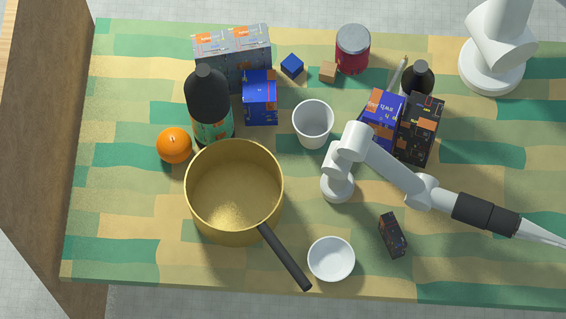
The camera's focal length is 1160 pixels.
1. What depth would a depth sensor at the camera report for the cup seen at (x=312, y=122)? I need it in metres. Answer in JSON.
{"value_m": 2.48}
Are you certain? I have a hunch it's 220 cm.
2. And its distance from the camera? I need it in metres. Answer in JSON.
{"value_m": 2.48}
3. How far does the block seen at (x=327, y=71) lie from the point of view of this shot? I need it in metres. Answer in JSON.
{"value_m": 2.5}
